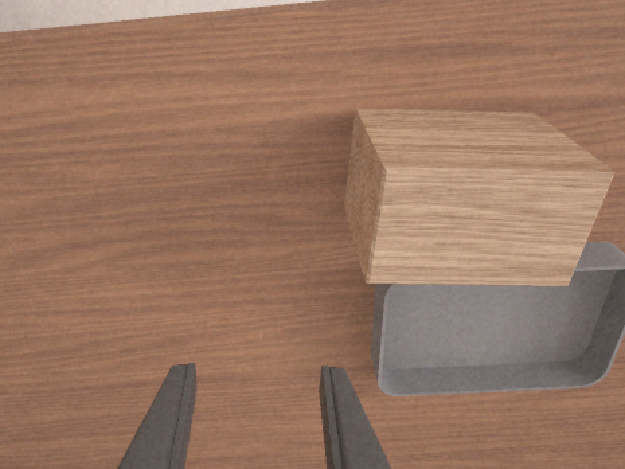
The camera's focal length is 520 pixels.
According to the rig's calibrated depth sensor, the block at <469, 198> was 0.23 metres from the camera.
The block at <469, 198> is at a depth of 0.23 metres.
